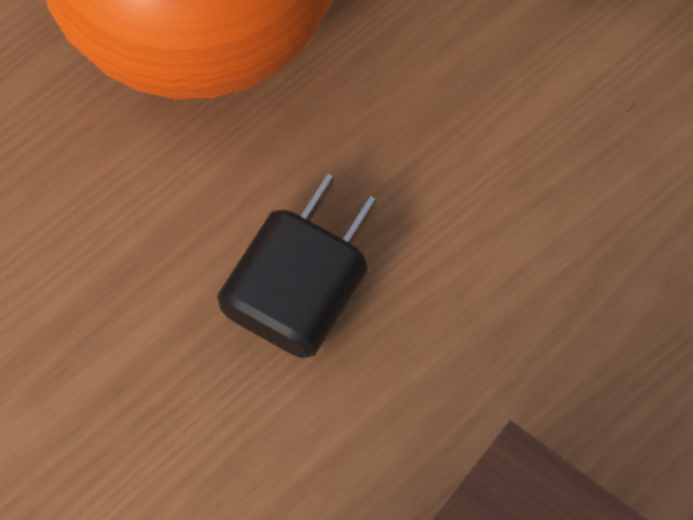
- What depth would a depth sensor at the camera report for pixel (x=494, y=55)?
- approximately 0.635 meters
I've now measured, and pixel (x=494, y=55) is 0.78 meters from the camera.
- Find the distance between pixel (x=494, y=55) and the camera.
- 0.78 meters
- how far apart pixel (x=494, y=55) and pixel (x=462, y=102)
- approximately 0.02 meters
